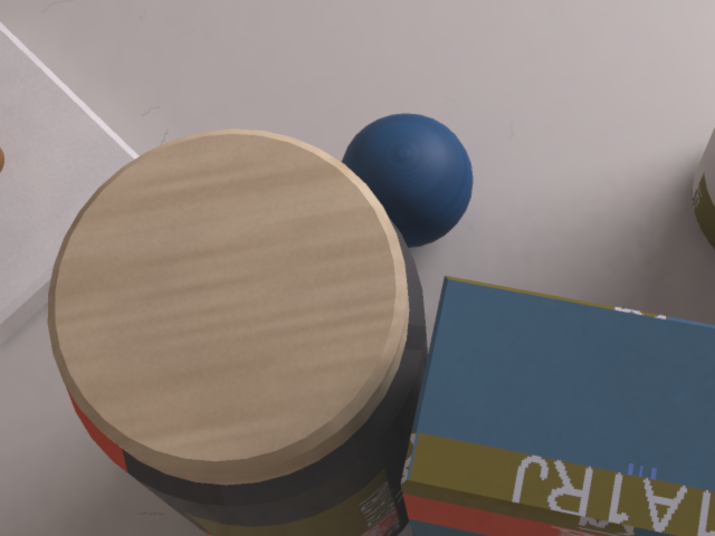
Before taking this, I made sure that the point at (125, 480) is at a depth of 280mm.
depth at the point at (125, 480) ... 280mm
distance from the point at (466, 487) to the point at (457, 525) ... 23mm
